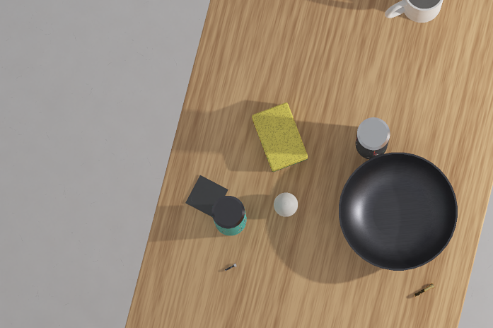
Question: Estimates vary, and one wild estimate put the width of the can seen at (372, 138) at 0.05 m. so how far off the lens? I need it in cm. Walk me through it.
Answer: Actual size ≈ 5.2 cm
Opposite edges: (356, 135), (388, 141)
Apparent size = √((388 - 356)² + (141 - 135)²) = 33 px
Focal length ≈ 2590 px
Depth = focal length × actual size / apparent size = 2590 × 5.2 / 33 = 408.1 cm
